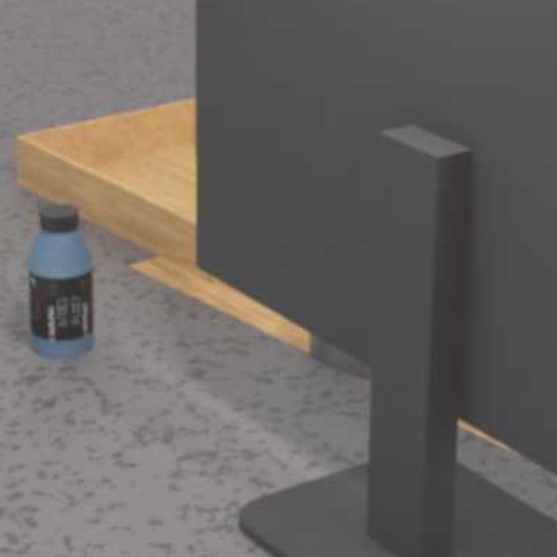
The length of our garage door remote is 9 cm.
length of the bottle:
12 cm
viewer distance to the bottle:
150 cm
